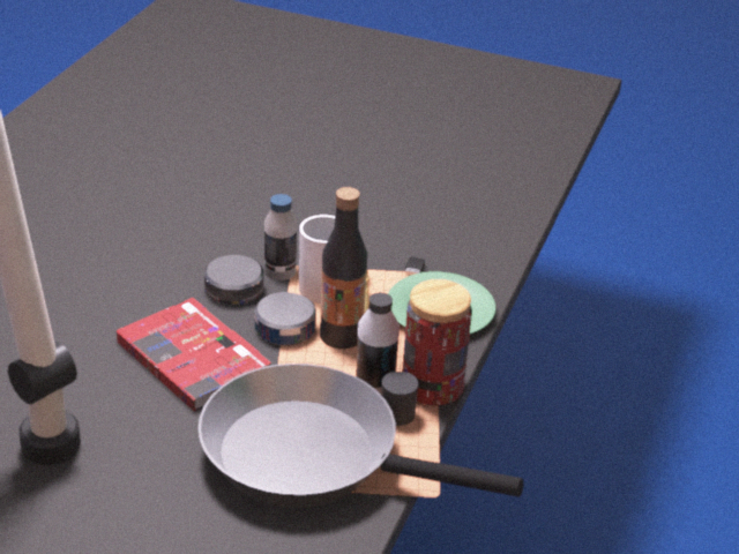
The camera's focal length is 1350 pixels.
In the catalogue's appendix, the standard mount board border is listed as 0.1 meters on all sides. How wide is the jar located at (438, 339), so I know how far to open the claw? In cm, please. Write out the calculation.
Depth ≈ 171.5 cm
Edges: (404, 339), (467, 344)
Size in pixels = sqrt((467 - 404)^2 + (344 - 339)^2) = 63 px
Actual size = depth * size in pixels / focal length = 171.5 * 63 / 1350 = 8.0 cm
